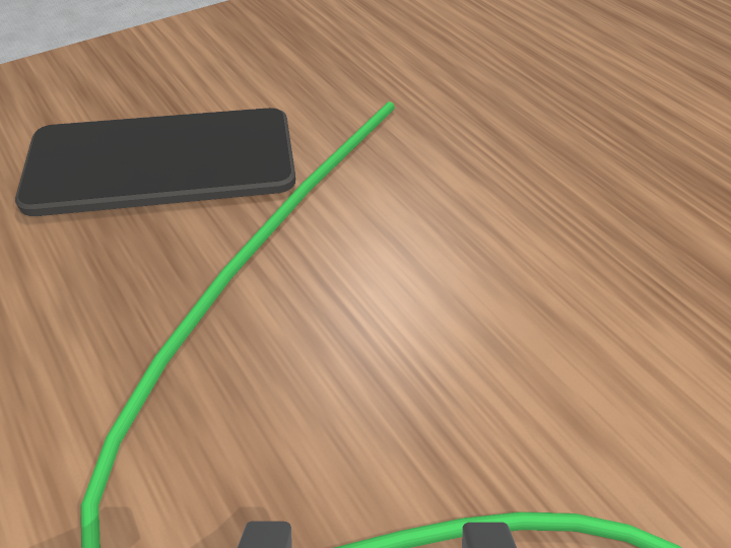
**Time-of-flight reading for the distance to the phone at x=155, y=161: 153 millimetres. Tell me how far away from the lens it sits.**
153 millimetres

